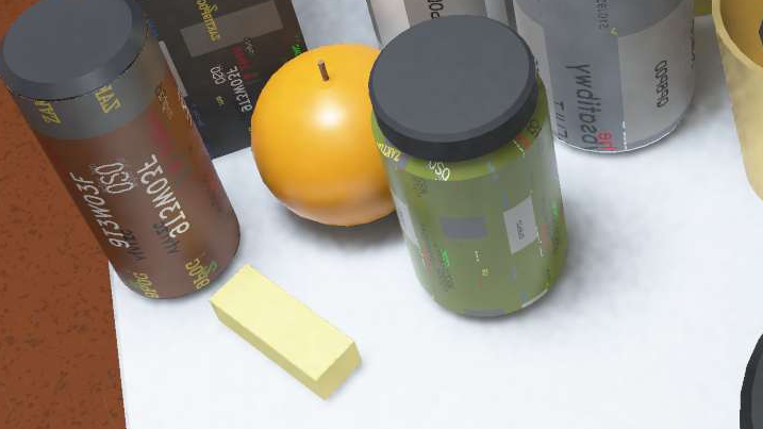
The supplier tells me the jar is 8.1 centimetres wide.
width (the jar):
8.1 centimetres.
